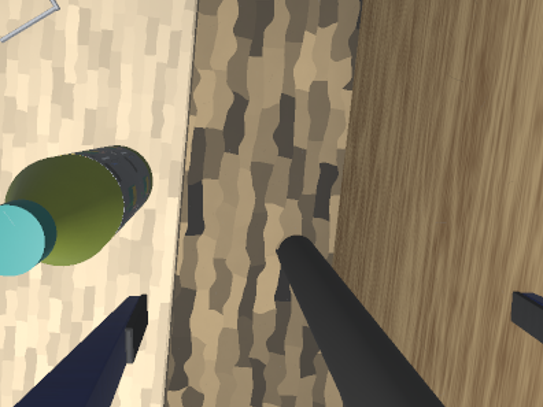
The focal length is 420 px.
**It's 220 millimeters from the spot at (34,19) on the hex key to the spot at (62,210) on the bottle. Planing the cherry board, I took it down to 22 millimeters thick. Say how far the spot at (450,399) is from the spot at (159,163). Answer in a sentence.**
Measured point to point, the spot at (450,399) and the spot at (159,163) are 444 millimeters apart.

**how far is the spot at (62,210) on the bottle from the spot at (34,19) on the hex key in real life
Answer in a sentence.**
The 3D distance between the spot at (34,19) on the hex key and the spot at (62,210) on the bottle comes to 220 millimeters.

